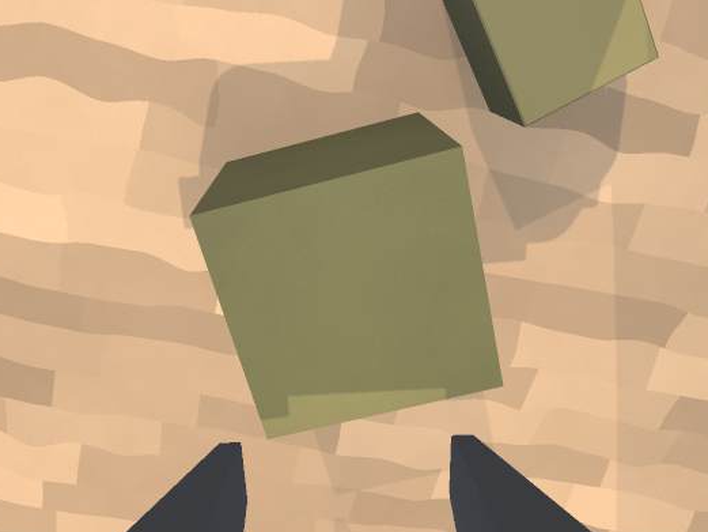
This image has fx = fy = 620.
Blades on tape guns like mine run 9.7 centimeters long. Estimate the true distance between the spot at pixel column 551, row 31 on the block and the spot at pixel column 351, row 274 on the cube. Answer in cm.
Around 7.8 centimeters

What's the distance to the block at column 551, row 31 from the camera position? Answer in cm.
Around 15.7 centimeters

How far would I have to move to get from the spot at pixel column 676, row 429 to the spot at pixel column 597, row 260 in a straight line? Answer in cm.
Around 8.2 centimeters

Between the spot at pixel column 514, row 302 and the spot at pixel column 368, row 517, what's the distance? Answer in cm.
Around 10.8 centimeters

